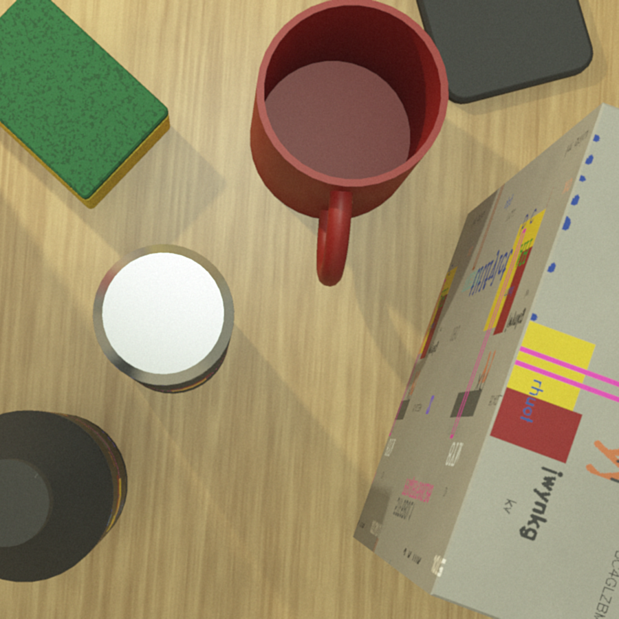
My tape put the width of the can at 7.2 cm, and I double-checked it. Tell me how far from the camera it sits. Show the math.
Actual span ≈ 7.2 cm (from the question)
Edges: (104, 275), (225, 356)
Span in the image = √((225 - 104)² + (356 - 275)²) = 146 px
Focal length ≈ 1370 px
Distance from the camera = focal length · actual span / span in the image = 1370 · 7.2 / 146 = 67.6 cm
